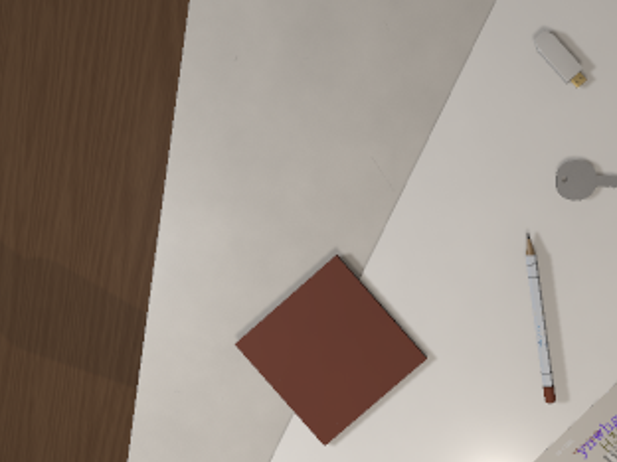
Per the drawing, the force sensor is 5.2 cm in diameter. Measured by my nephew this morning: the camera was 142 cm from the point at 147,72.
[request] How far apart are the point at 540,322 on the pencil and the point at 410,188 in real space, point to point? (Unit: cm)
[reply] 15 cm
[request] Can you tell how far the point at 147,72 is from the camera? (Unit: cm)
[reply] It's 142 cm, as stated.
